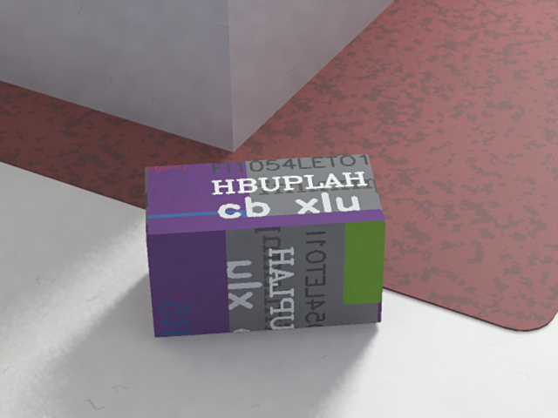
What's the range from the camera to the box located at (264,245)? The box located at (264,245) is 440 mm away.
440 mm.

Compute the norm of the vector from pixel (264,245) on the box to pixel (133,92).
Approx. 151 mm.

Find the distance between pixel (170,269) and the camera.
Approx. 442 mm.

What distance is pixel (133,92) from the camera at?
Approx. 565 mm.

